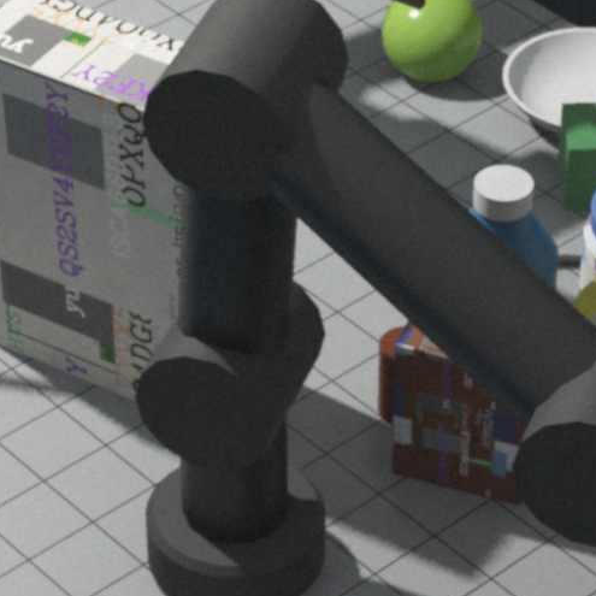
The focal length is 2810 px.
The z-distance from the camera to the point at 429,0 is 1.7m.
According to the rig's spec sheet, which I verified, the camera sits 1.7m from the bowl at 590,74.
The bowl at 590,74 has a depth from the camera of 1.7m.
